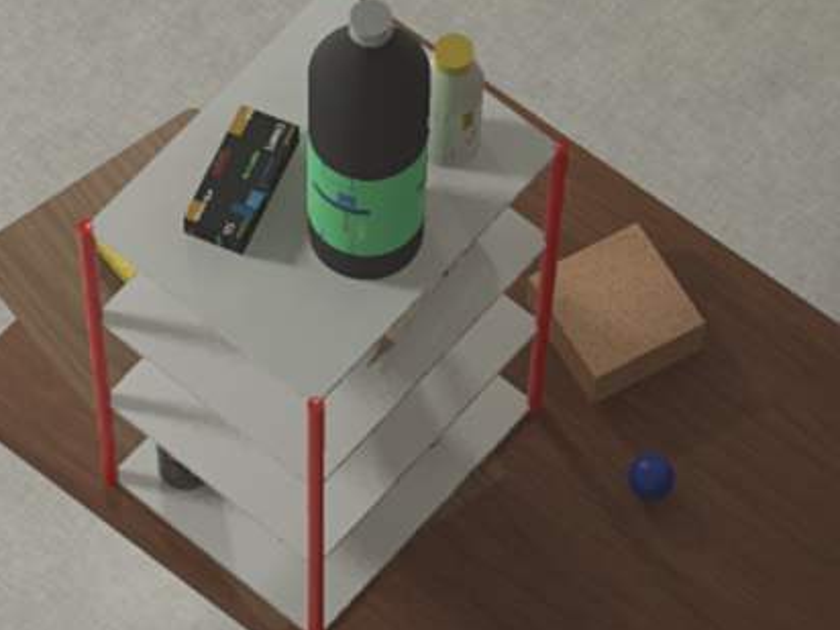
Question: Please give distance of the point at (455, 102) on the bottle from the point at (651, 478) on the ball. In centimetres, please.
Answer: 55

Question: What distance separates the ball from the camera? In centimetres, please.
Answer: 351

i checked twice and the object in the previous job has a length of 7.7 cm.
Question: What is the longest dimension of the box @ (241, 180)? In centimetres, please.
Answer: 11

